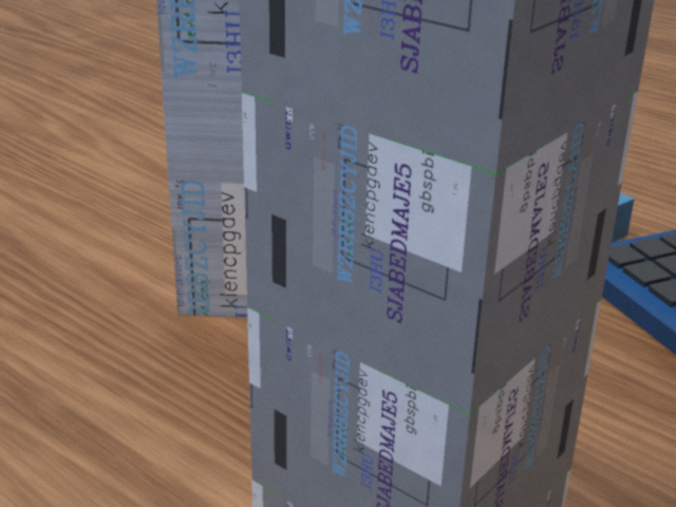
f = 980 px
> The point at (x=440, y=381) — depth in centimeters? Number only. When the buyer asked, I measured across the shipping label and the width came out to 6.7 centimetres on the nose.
24.2
